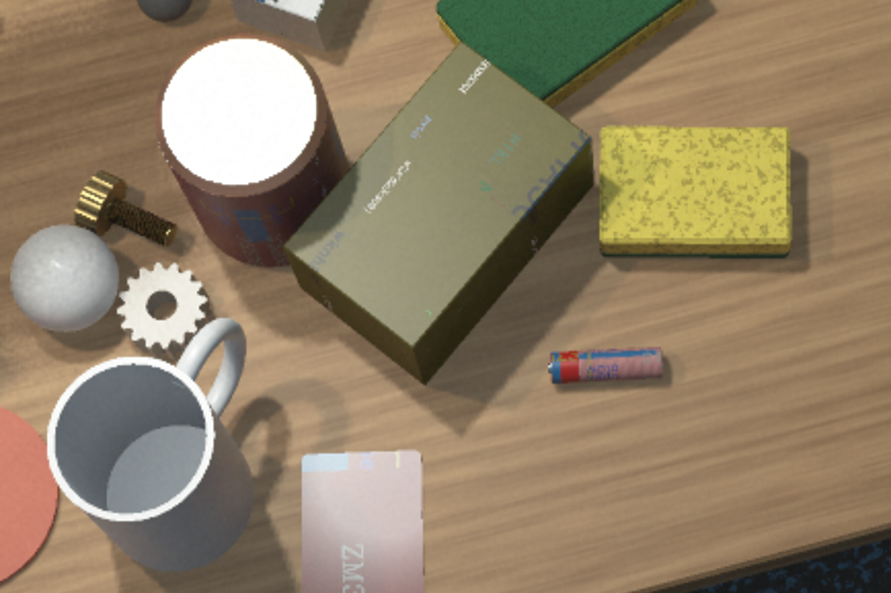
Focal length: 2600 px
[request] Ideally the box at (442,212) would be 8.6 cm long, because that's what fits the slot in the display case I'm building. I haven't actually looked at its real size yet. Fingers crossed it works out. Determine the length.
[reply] 13.2 cm.
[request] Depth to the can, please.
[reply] 109.9 cm.
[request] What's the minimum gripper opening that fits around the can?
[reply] 6.9 cm.
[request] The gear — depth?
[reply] 118.1 cm.
